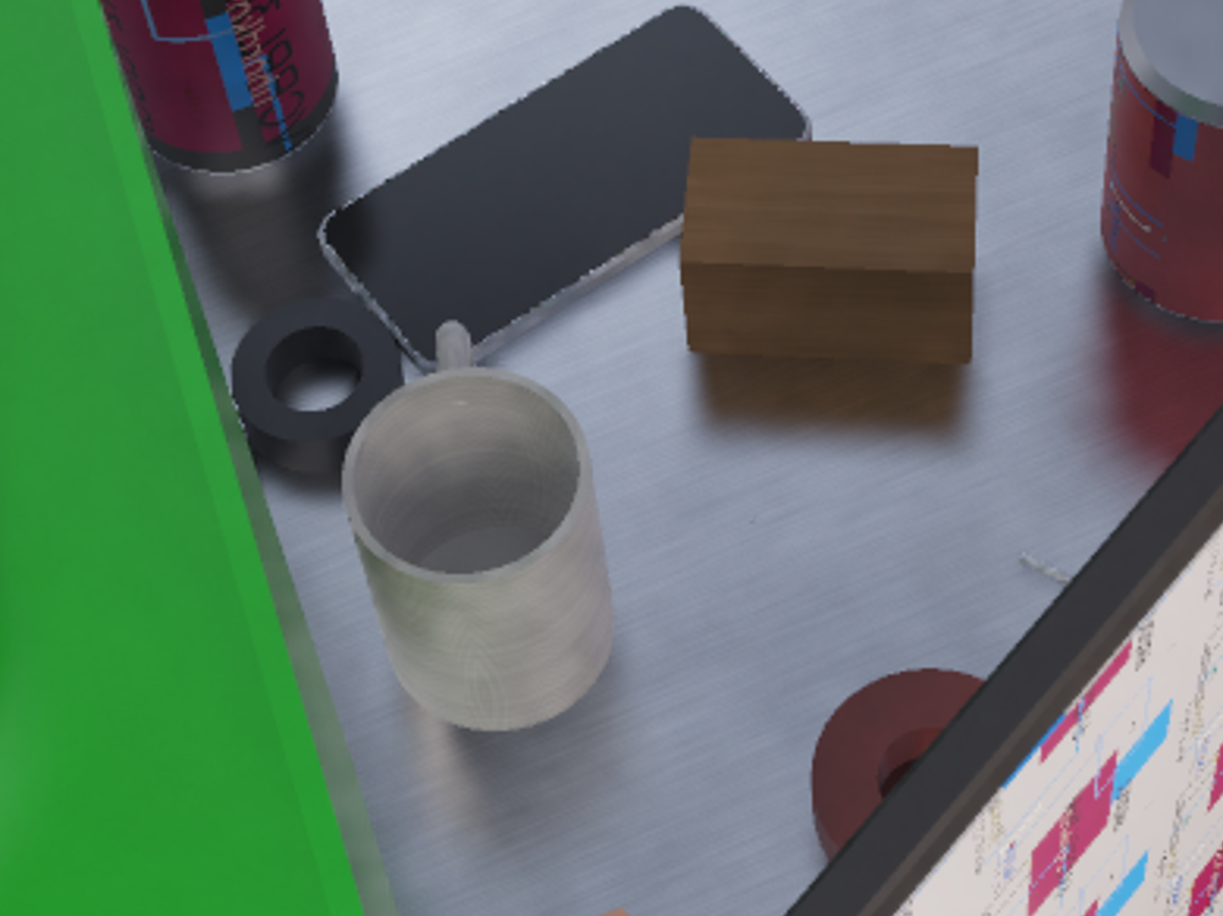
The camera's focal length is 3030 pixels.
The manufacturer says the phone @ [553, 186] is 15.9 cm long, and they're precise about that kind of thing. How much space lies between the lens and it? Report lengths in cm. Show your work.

Real size = 15.9 cm, as given
Endpoints: (370, 308), (757, 63)
Size in pixels = √((757 − 370)² + (308 − 63)²) = 458 px
Distance from the camera = focal length × real size ÷ size in pixels = 3030 × 15.9 ÷ 458 = 105.2 cm
